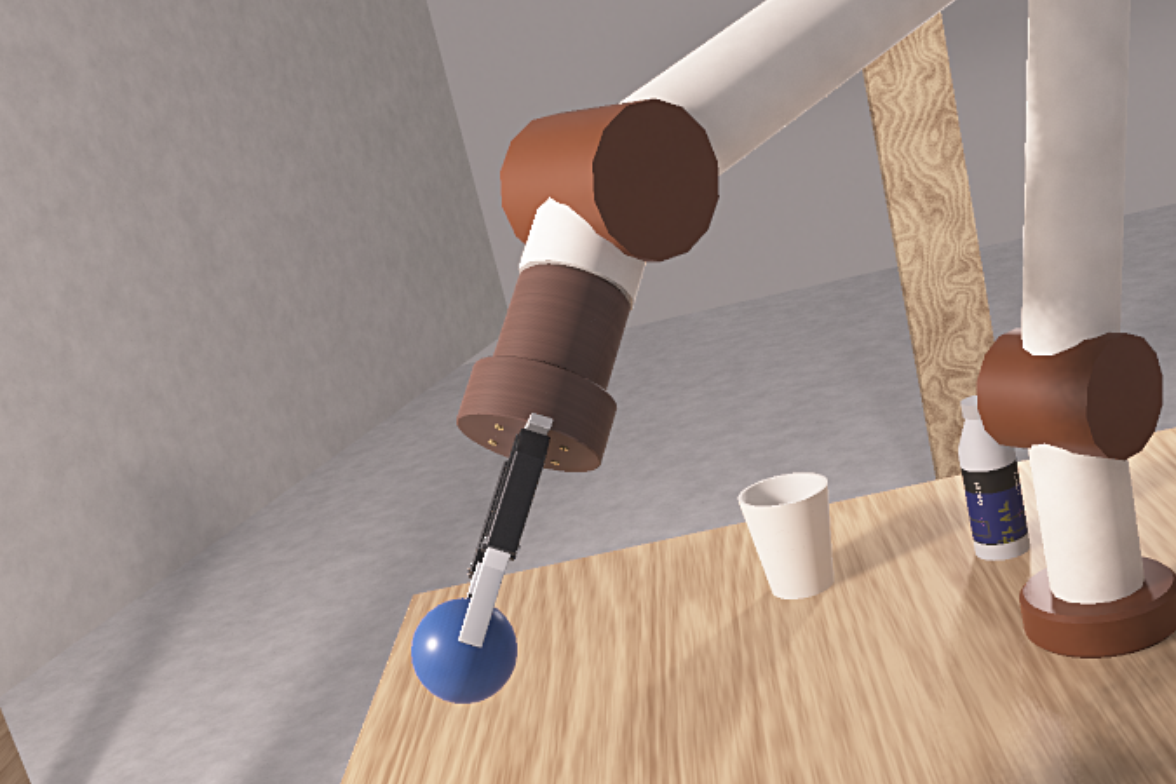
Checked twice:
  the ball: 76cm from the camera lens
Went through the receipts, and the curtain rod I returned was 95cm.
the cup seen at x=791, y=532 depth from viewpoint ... 129cm
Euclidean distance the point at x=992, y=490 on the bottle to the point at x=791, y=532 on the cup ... 18cm
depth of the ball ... 76cm
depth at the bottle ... 128cm
